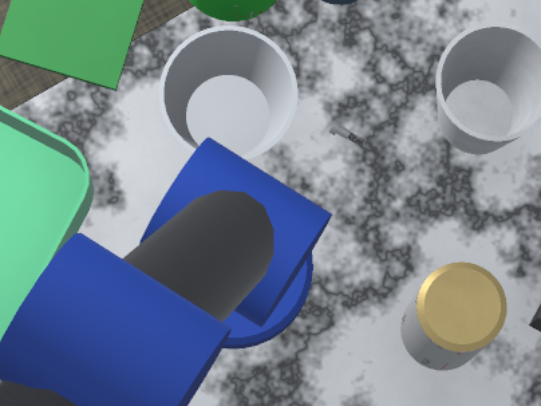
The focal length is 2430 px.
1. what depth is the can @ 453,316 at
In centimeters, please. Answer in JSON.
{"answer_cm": 142}
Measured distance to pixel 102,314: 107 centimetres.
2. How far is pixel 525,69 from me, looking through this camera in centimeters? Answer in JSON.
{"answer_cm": 151}
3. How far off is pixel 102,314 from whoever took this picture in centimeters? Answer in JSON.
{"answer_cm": 107}
